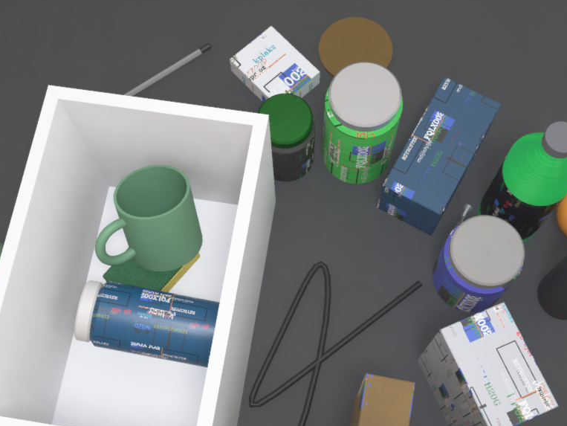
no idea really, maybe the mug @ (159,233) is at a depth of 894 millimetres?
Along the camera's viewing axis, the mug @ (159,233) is 829 millimetres out.
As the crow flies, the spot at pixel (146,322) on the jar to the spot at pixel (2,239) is 234 millimetres.
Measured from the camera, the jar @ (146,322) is 826 millimetres away.
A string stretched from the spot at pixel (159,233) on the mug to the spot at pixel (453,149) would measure 318 millimetres.
